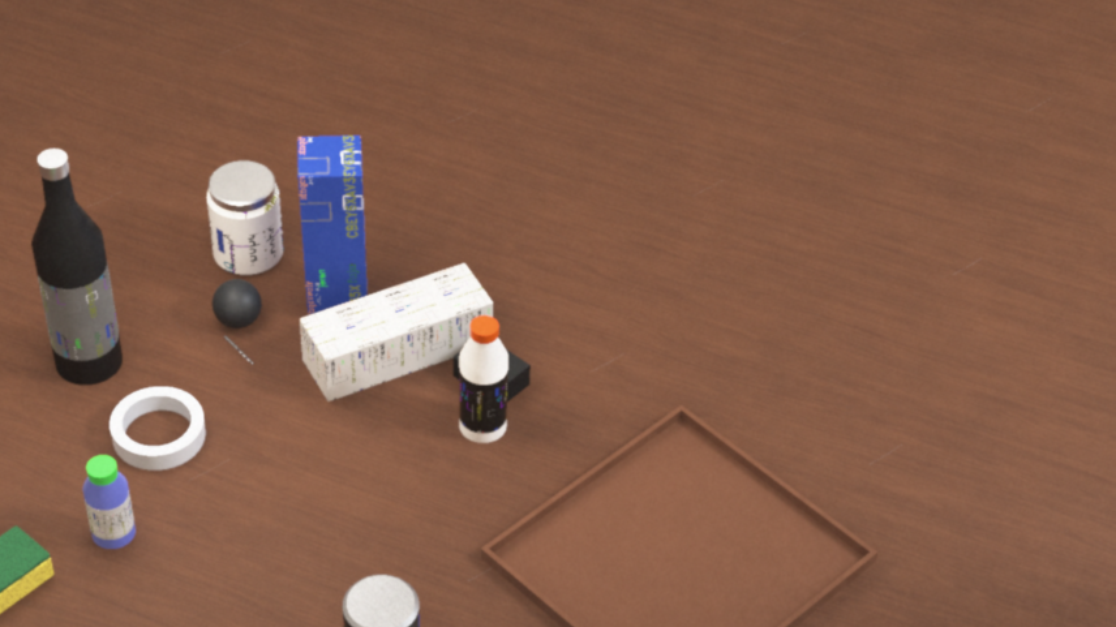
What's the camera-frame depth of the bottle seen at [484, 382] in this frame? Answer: 2.29 m
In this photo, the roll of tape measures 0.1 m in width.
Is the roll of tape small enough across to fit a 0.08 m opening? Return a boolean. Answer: False
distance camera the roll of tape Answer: 2.29 m
